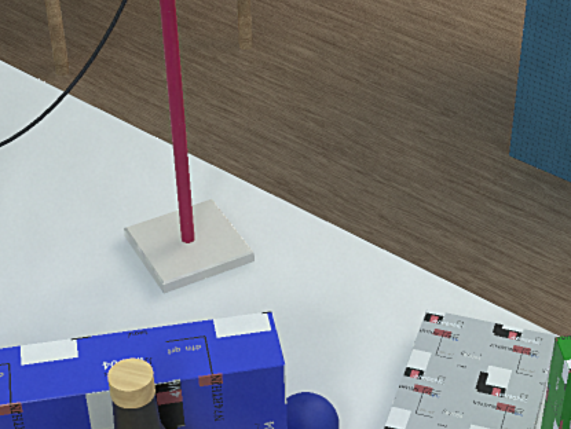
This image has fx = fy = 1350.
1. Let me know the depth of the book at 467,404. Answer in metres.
1.142 metres
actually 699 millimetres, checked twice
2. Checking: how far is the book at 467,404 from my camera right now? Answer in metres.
0.699 metres
